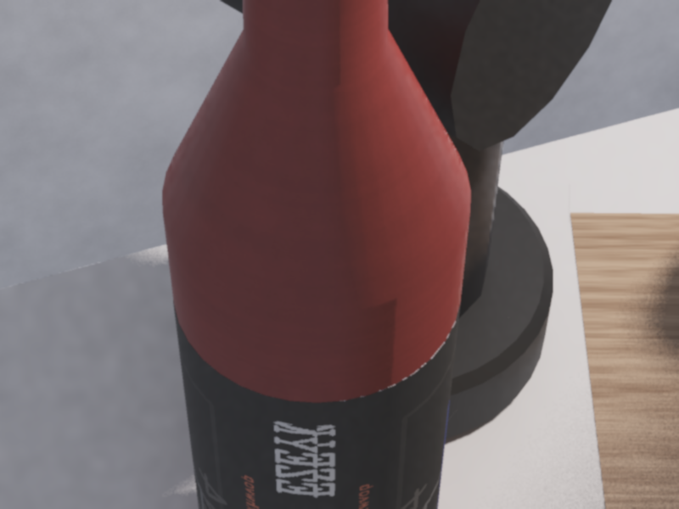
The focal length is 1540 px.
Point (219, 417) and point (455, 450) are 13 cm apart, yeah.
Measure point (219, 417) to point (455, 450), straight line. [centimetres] 13 cm.
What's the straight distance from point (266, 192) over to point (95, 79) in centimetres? About 52.9 cm.
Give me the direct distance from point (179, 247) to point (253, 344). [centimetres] About 2.3 cm.
